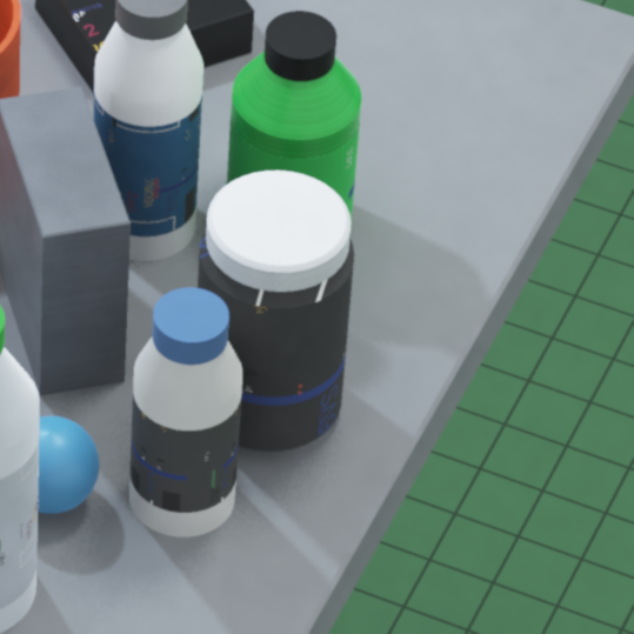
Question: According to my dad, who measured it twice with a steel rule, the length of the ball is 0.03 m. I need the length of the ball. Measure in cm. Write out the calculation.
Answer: Real size = 3.0 cm, as given
There's nothing to calculate: the length is 3.0 cm.
